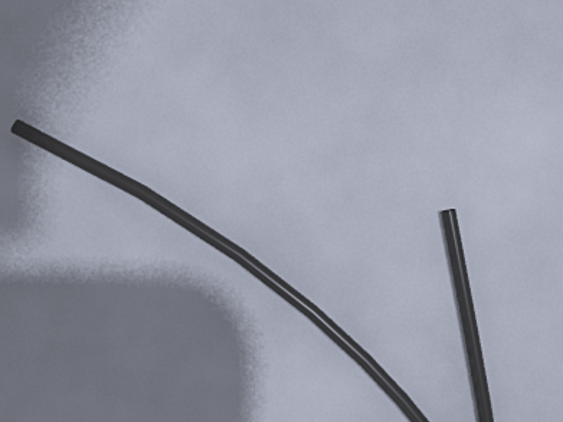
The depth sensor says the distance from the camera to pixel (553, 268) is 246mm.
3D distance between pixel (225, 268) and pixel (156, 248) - 21mm
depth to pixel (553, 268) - 246mm
